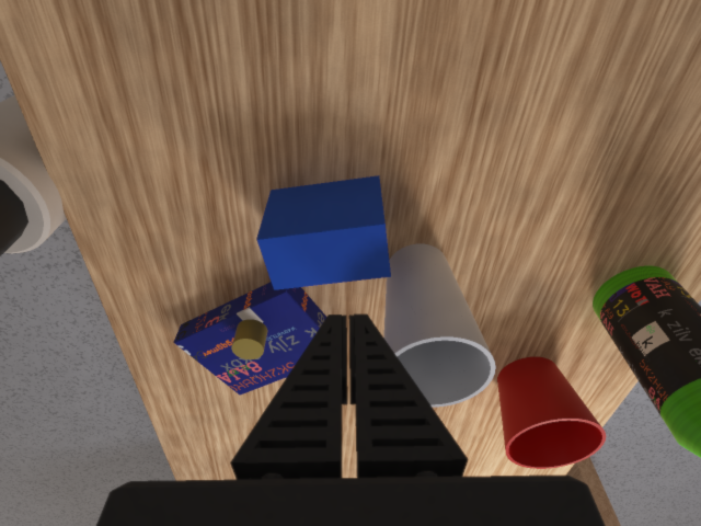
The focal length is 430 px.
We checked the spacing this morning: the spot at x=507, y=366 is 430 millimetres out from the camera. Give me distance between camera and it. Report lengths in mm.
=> That's given as 430 millimetres.
